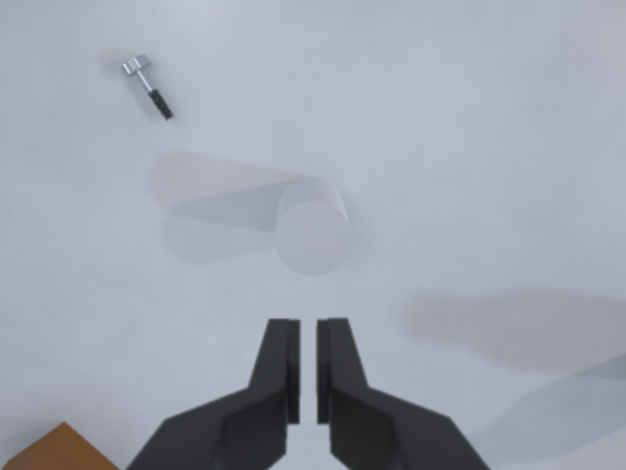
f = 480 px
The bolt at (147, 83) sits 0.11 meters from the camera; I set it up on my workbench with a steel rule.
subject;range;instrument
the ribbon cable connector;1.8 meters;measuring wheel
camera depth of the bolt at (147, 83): 0.11 meters
